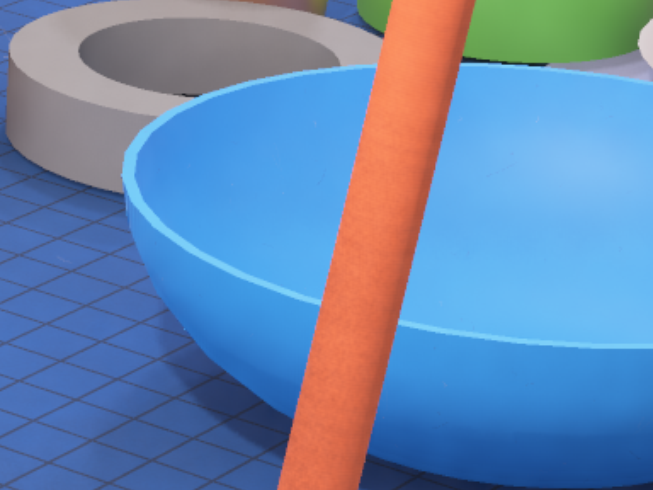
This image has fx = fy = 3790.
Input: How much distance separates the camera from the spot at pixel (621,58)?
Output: Approximately 120.1 centimetres.
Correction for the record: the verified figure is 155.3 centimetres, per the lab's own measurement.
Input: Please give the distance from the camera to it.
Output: 155.3 centimetres.
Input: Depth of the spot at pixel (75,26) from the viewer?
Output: Approximately 143.9 centimetres.
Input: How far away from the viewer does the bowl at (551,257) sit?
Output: Approximately 128.1 centimetres.
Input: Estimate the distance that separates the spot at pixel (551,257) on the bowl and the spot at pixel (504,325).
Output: Approximately 3.8 centimetres.
